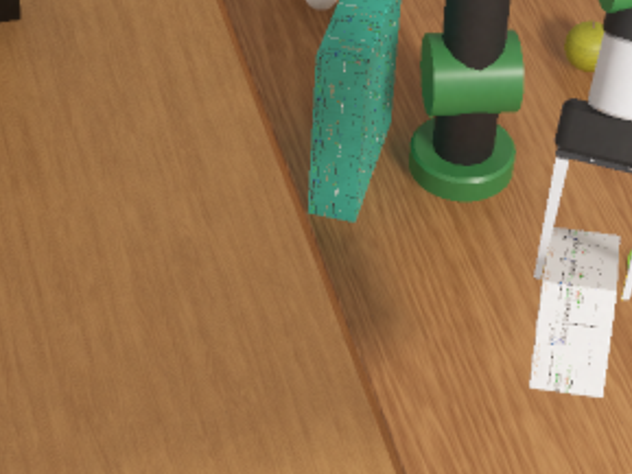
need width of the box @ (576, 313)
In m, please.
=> Approximately 0.06 meters.
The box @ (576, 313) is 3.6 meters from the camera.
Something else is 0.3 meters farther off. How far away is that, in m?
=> That comes to 3.9 meters.
